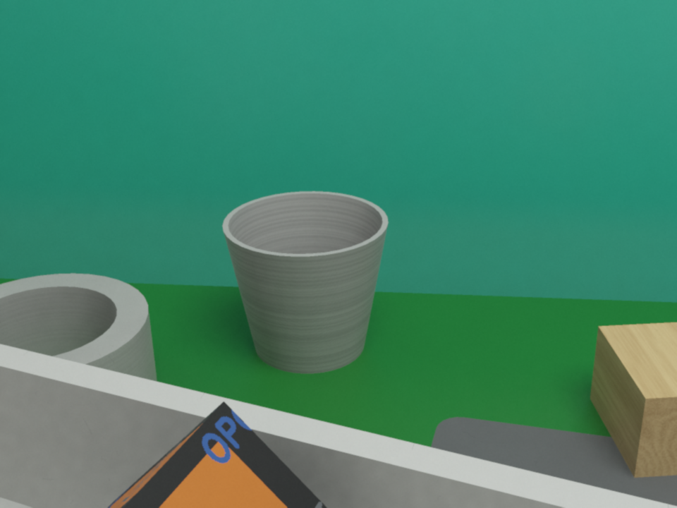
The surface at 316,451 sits 32.6 centimetres from the camera.
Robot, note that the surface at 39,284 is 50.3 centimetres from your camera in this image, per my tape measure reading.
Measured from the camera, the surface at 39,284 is 50.3 centimetres away.
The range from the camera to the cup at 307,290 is 47.3 centimetres.
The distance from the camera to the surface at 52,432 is 38 centimetres.
